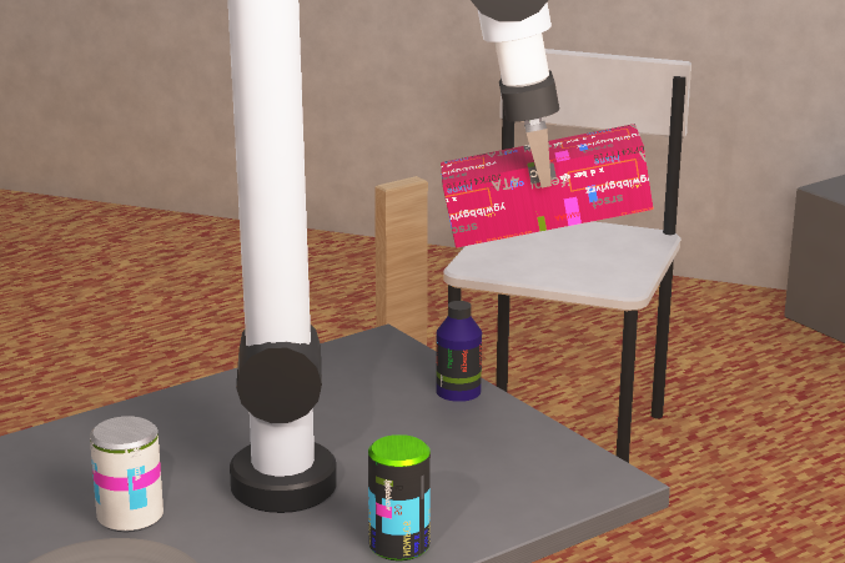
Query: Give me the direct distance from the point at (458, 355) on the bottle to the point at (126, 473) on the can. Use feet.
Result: 1.6 feet
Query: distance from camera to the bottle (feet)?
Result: 6.9 feet
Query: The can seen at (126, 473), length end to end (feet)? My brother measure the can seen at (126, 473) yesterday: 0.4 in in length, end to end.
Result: 0.4 in can't be right. It looks like about 0.4 feet.
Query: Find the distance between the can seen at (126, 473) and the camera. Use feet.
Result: 5.9 feet
